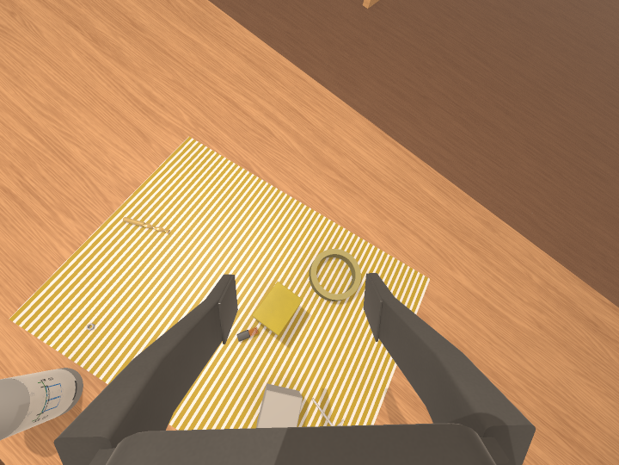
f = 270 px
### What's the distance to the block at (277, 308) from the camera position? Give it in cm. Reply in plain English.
Looks like 42.4cm.

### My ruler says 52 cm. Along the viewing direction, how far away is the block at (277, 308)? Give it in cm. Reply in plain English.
Using the given value, 52cm.

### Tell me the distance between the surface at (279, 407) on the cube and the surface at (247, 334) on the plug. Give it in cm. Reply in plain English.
I get 15.2cm.

